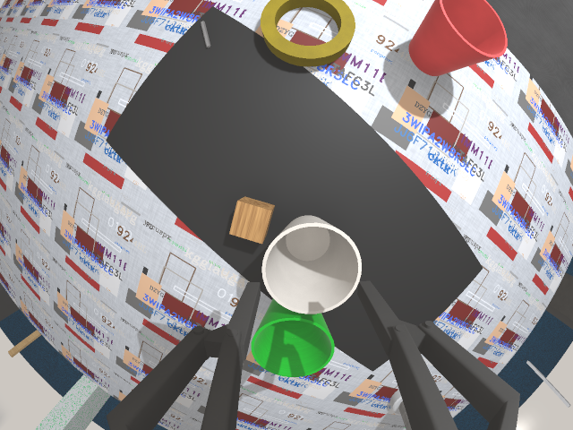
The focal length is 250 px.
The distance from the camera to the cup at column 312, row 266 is 276 mm.
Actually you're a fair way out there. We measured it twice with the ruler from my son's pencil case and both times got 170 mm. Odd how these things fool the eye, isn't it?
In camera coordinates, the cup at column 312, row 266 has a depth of 170 mm.
